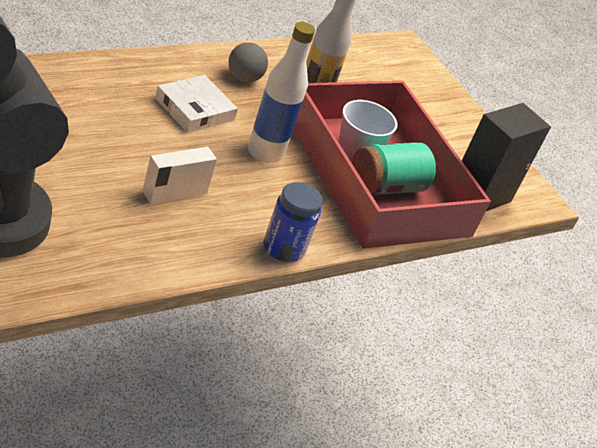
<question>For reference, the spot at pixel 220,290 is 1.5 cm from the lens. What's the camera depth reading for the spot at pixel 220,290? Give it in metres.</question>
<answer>About 1.46 m, going by the photo. Is 1.5 cm a typo?</answer>
